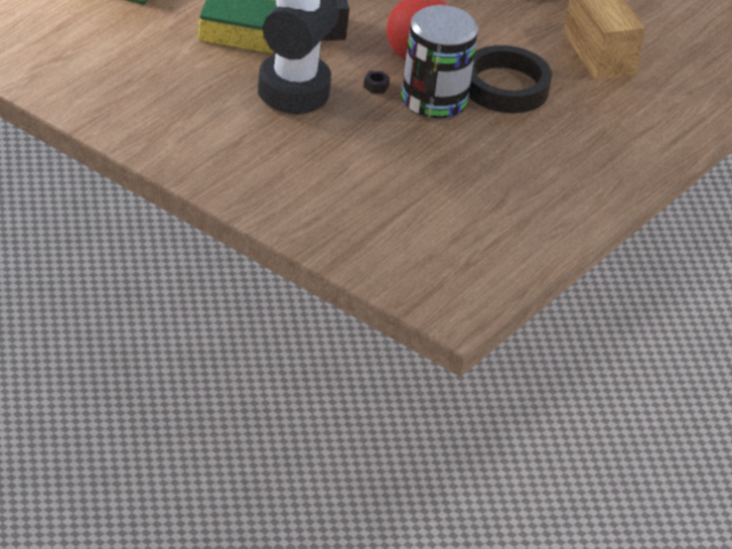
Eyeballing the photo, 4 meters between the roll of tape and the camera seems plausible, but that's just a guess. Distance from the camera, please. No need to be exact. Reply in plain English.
Approximately 3.4 meters.
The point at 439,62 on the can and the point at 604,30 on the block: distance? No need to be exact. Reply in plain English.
Looks like 0.2 meters.
